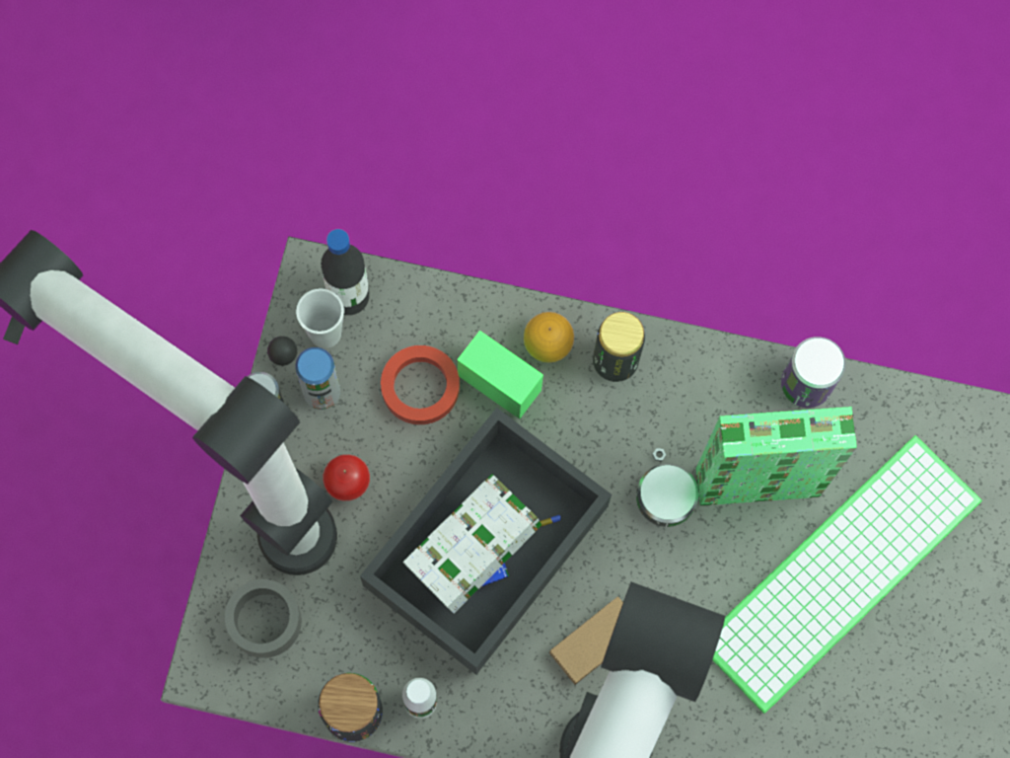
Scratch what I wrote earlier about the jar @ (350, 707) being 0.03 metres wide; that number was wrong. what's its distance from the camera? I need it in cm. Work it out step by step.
Physical span ≈ 7.9 cm
Opposite edges: (321, 717), (379, 697)
Span in the image = √((379 - 321)² + (717 - 697)²) = 61 px
Focal length ≈ 1940 px
Depth = focal length · physical span / span in the image = 1940 · 7.9 / 61 = 251.2 cm
